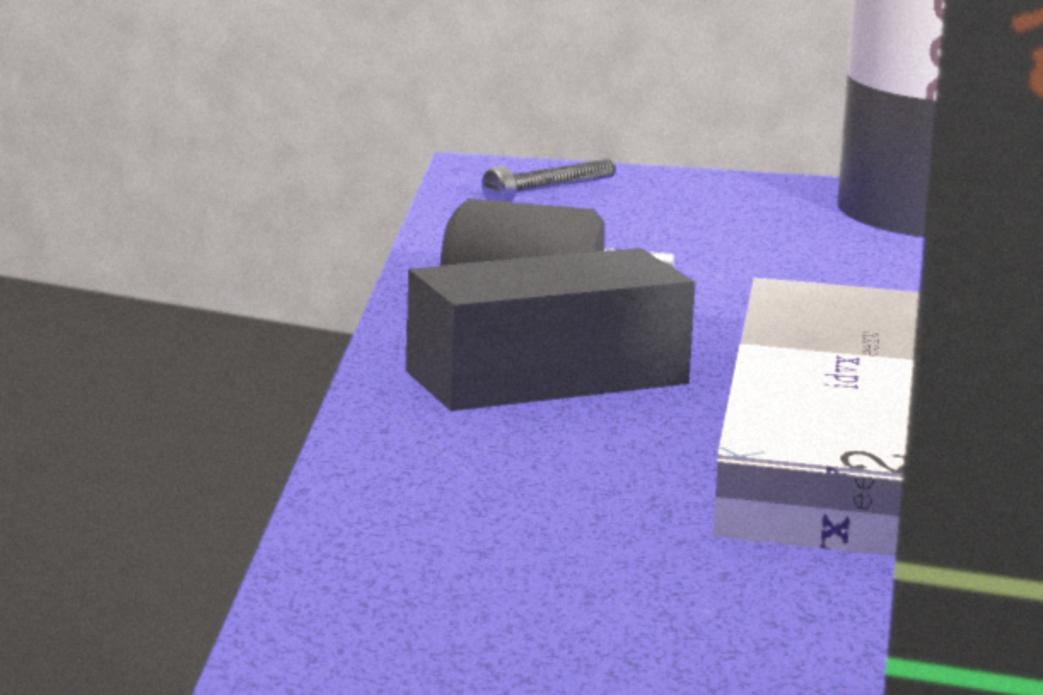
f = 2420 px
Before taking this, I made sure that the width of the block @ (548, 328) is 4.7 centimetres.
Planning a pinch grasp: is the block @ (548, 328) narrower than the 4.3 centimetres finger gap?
no
